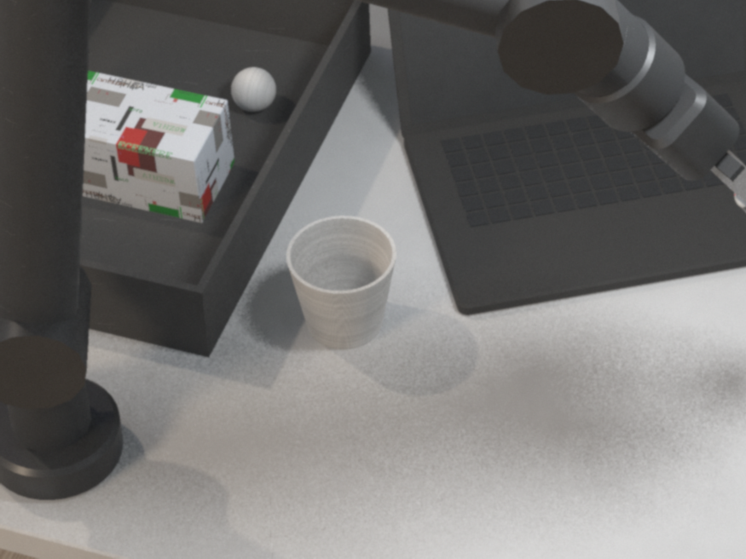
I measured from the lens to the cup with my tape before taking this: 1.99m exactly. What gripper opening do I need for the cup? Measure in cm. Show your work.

Depth: about 199.0 cm (given)
Opposite edges: (290, 271), (388, 291)
Size in the image = sqrt((388 - 290)^2 + (291 - 271)^2) = 100 px
Focal length: about 2480 px
Actual size = depth * size in the image / focal length = 199.0 * 100 / 2480 = 8.0 cm
